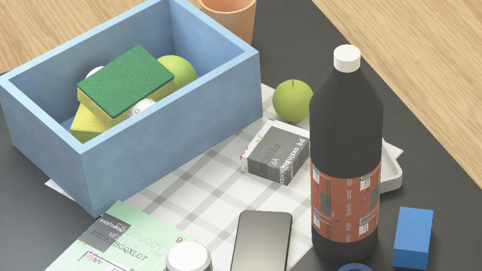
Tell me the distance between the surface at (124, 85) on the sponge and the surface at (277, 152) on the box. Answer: 0.23 m
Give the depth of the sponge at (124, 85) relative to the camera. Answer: 1.55 m
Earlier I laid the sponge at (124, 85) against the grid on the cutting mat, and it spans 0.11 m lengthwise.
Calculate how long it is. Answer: 0.11 m
